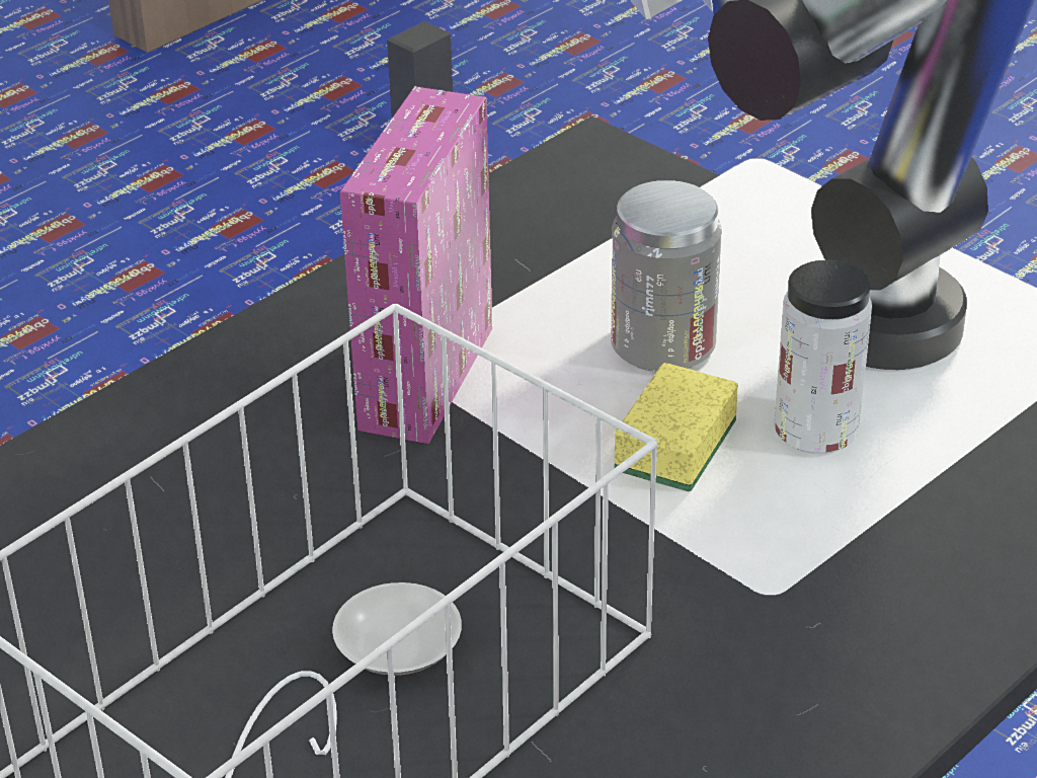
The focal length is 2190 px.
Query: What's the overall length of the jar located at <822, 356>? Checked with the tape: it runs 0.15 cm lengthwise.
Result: 0.15 cm can't be right. It looks like about 0.15 m.
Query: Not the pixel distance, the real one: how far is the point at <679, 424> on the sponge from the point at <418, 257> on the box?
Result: Looks like 0.23 m.
